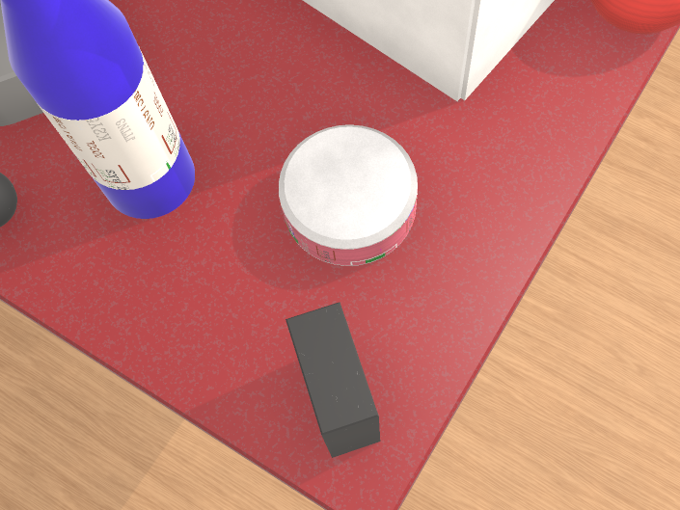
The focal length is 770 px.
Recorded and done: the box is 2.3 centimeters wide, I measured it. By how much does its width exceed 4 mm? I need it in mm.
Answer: 19 mm.
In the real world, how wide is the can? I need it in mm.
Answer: Approx. 66 mm.
